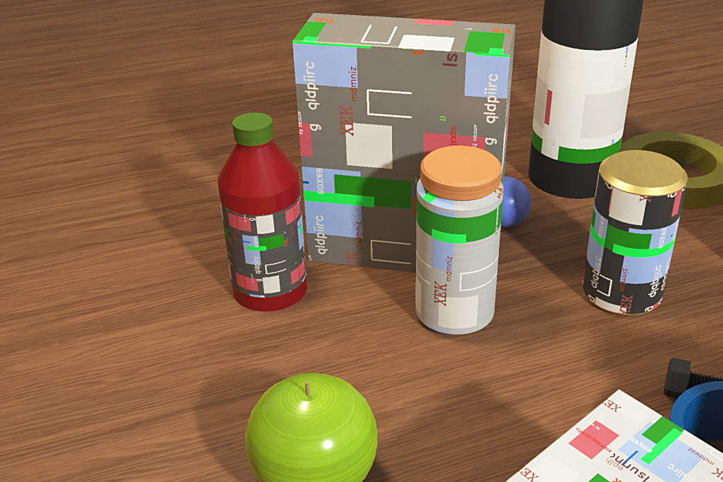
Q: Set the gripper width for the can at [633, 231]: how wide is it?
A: 6.4 centimeters
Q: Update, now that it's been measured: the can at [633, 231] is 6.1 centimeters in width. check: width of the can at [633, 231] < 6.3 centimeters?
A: yep
